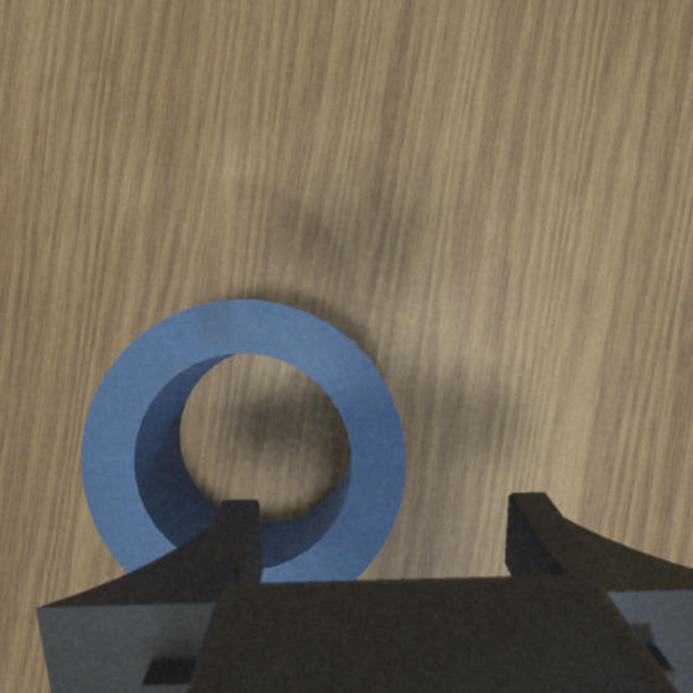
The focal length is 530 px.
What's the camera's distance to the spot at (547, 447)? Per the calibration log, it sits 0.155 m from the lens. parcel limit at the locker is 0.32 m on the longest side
0.155 m.
